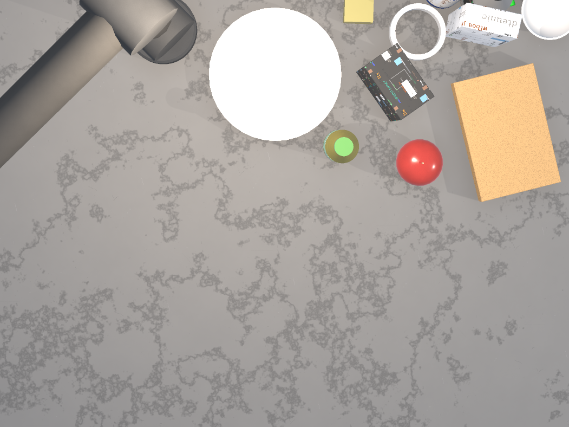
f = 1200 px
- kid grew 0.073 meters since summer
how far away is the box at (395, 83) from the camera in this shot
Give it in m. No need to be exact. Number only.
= 1.9
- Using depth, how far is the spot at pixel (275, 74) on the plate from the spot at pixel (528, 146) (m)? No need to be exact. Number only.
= 0.4
